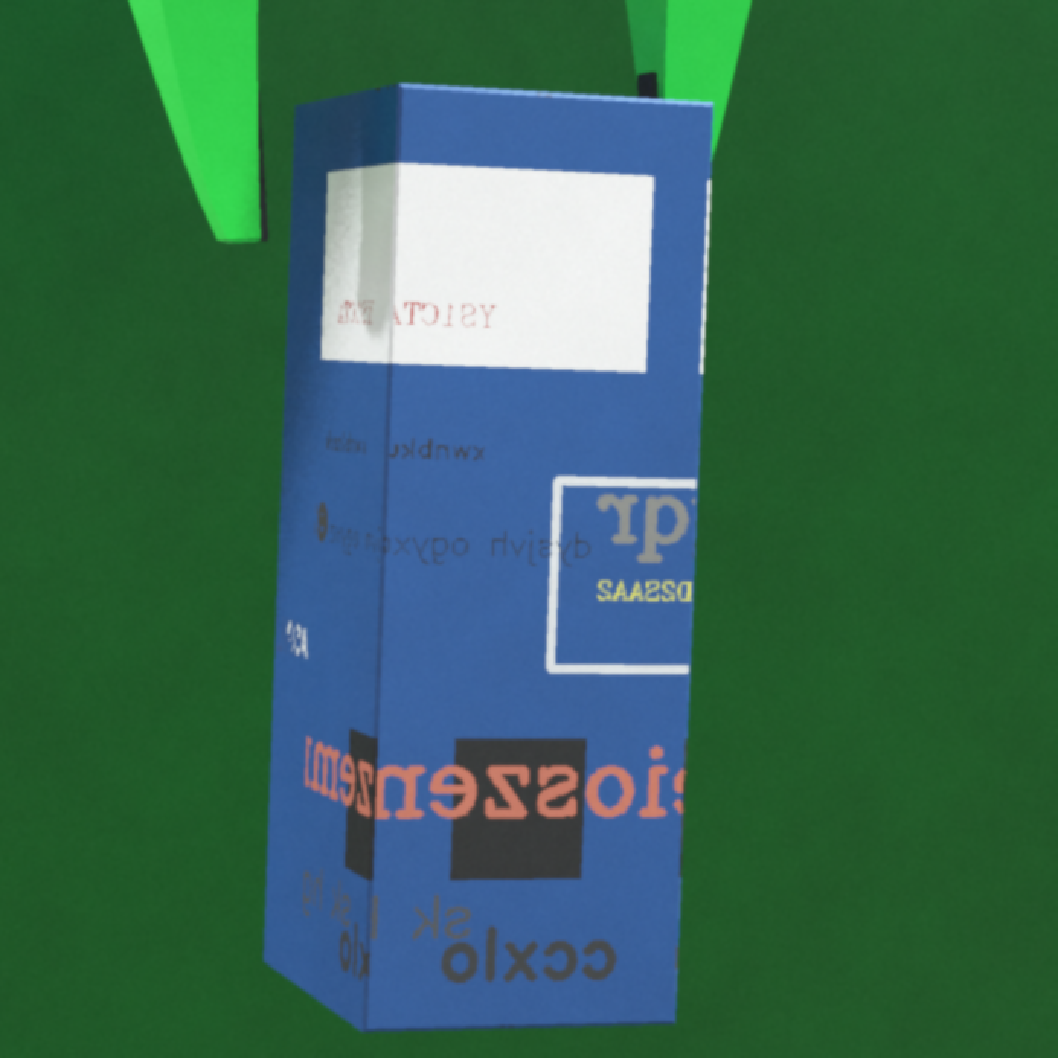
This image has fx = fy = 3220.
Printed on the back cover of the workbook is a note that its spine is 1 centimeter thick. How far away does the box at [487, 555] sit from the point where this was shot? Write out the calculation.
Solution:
True span: about 19.2 cm
Opposite edges: (470, 1027), (504, 90)
Apparent span = sqrt((504 - 470)^2 + (1027 - 90)^2) = 938 px
Depth = focal length * true span / apparent span = 3220 * 19.2 / 938 = 65.9 cm
